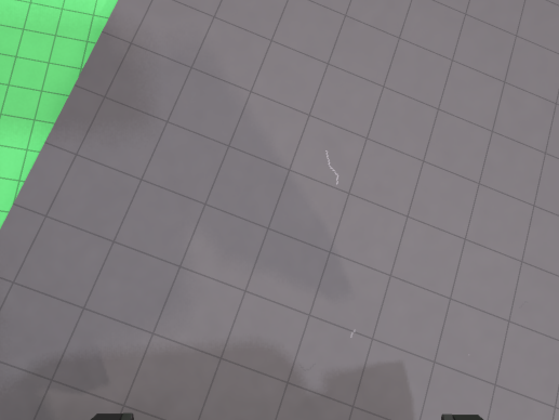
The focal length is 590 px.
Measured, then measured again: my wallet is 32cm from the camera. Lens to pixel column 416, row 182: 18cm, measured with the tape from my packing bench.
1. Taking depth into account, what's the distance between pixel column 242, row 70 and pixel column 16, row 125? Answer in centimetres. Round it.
7cm.
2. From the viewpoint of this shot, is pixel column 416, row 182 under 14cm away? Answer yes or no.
No.
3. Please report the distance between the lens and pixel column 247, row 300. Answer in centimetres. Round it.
16cm.
